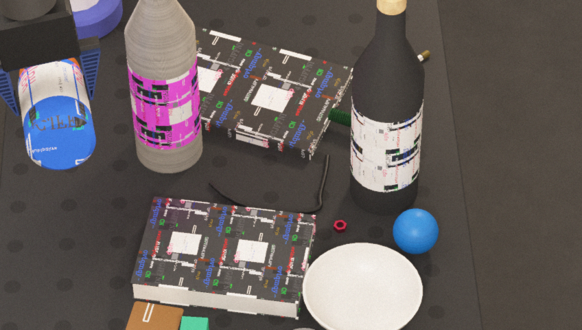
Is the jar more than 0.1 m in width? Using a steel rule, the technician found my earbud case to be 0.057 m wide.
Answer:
Nope
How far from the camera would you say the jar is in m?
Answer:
1.91
